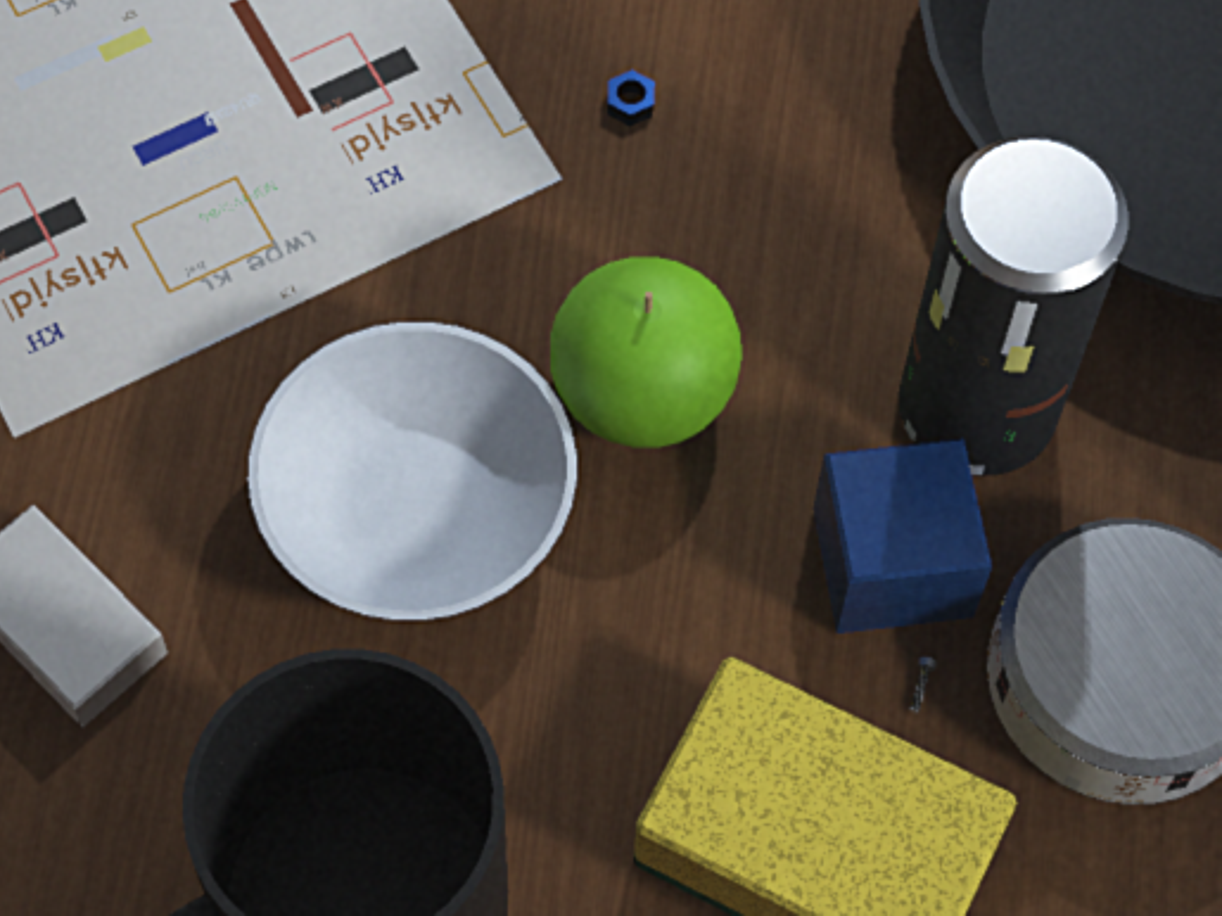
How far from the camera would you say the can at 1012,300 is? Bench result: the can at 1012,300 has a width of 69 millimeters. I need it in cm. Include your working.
True span: about 6.9 cm, as given
Edges: (929, 275), (1090, 334)
Apparent span = sqrt((1090 - 929)^2 + (334 - 275)^2) = 171 px
Focal length: about 2780 px
Distance = focal length * true span / apparent span = 2780 * 6.9 / 171 = 112.2 cm
